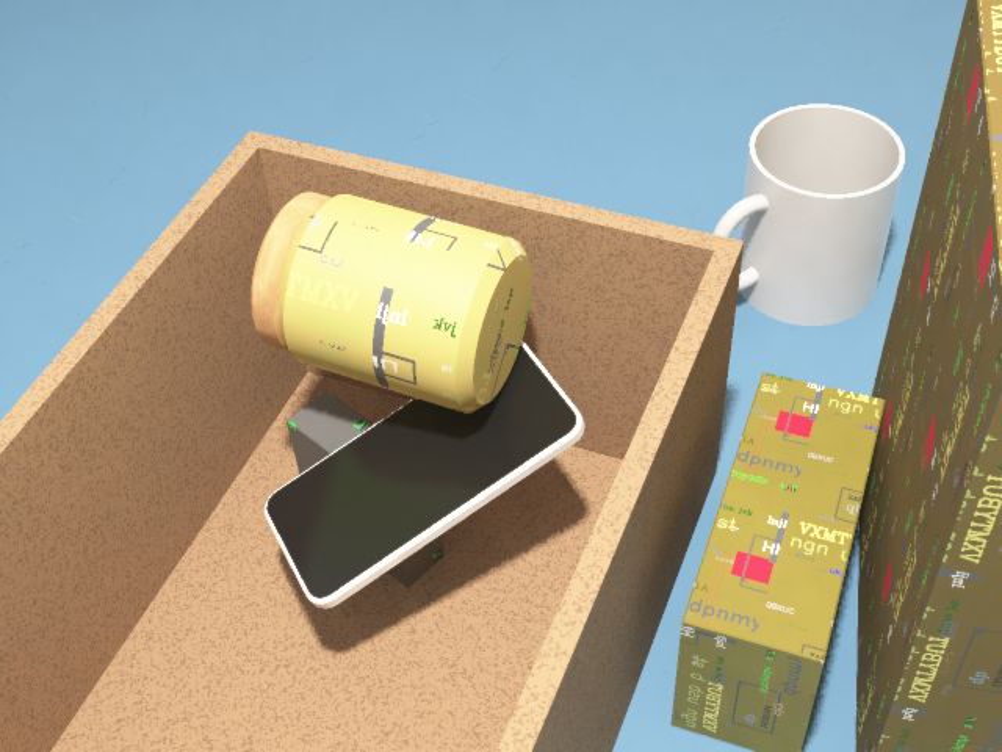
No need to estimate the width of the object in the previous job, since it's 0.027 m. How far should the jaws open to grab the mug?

0.089 m.

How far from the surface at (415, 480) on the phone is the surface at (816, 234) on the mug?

0.287 m.

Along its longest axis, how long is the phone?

0.15 m.

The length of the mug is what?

0.131 m.

